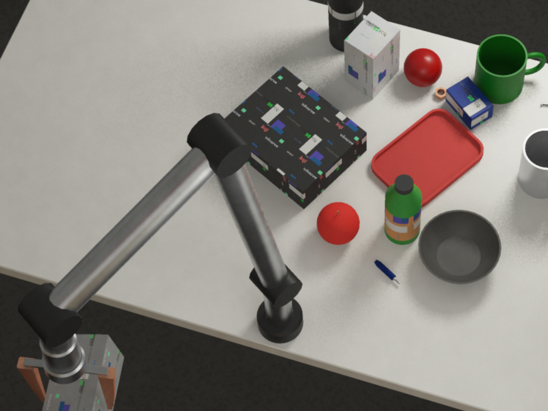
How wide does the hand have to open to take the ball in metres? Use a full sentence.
Measured across, the ball comes to 0.07 metres.
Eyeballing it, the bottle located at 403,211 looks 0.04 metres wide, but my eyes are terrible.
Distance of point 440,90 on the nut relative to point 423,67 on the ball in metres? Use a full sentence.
The direct distance between point 423,67 on the ball and point 440,90 on the nut works out to 0.07 metres.
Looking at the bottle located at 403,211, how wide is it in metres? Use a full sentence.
Edge to edge, the bottle located at 403,211 spans 0.06 metres.
